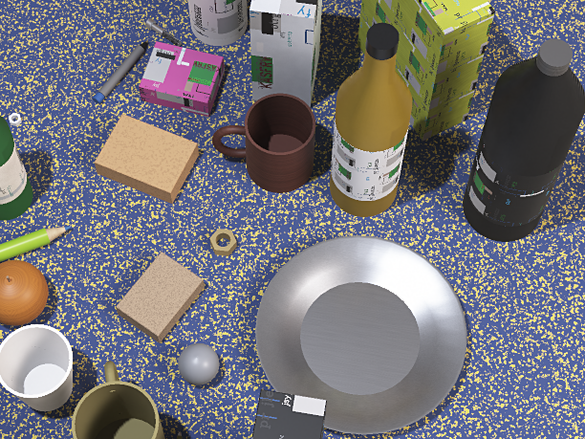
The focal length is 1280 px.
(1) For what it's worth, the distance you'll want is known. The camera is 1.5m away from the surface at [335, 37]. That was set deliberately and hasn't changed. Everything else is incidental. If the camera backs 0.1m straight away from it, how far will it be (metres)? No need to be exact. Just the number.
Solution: 1.6
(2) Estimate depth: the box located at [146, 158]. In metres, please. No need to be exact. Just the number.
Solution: 1.4
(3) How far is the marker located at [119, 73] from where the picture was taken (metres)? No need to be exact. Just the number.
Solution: 1.5
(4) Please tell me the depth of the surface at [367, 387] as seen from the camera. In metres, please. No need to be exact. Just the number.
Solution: 1.3
